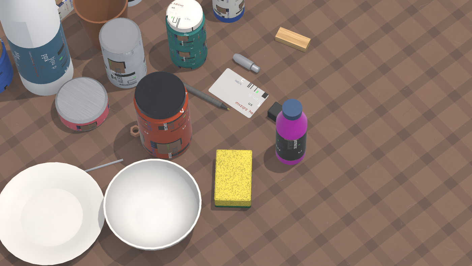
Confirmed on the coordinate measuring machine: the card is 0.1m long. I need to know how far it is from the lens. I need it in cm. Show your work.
Physical span: about 10.0 cm (your figure)
Endpoints: (217, 79), (259, 106)
Span in pixels = sqrt((259 - 217)^2 + (106 - 79)^2) = 50 px
Focal length: about 1290 px
Depth = focal length * physical span / span in pixels = 1290 * 10.0 / 50 = 258.0 cm
